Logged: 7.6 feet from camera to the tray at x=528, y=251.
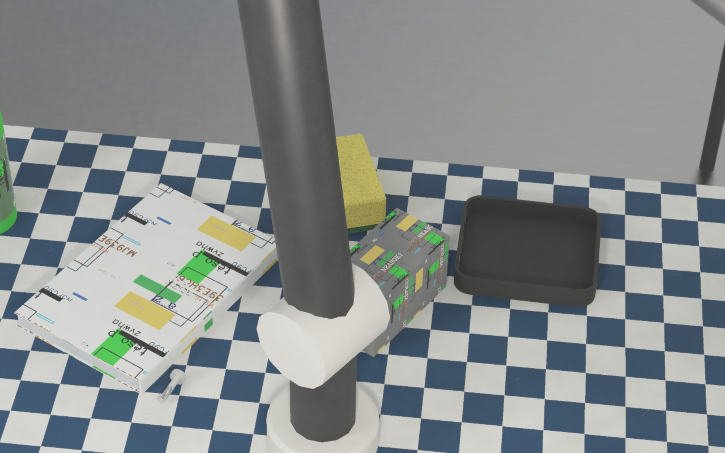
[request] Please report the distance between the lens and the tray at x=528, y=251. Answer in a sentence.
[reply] The distance between the lens and the tray at x=528, y=251 is 7.6 feet.
